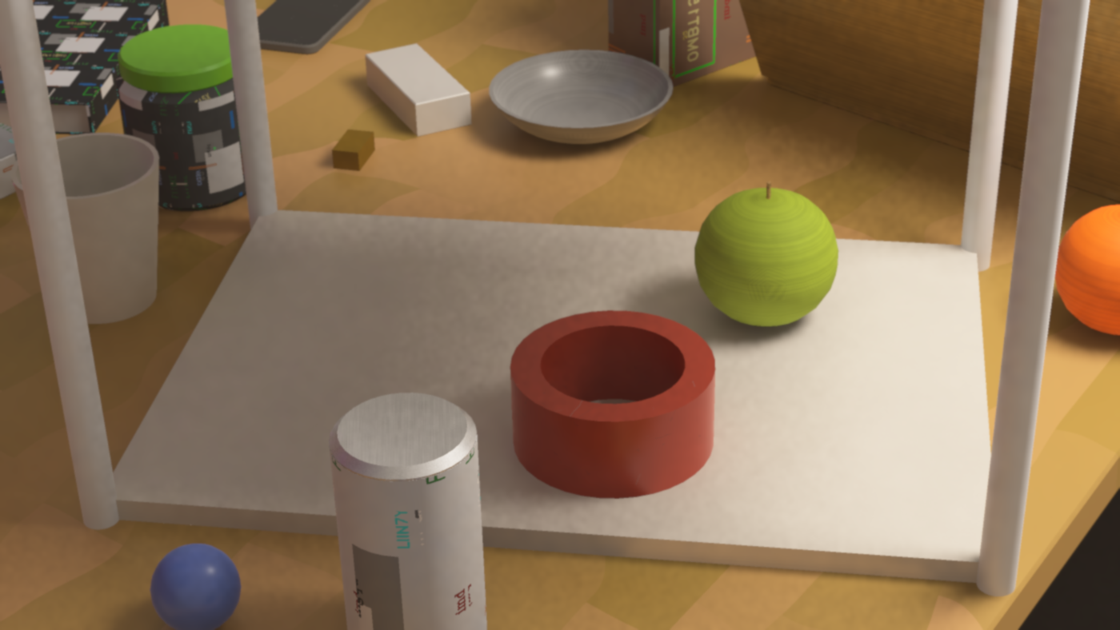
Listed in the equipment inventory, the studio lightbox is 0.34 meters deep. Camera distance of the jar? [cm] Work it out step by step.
Actual size ≈ 12.4 cm
Endpoints: (168, 26), (189, 210)
Apparent size = √((189 − 168)² + (210 − 26)²) = 185 px
Focal length ≈ 1980 px
Distance from the camera = focal length × actual size ÷ apparent size = 1980 × 12.4 ÷ 185 = 132.7 cm
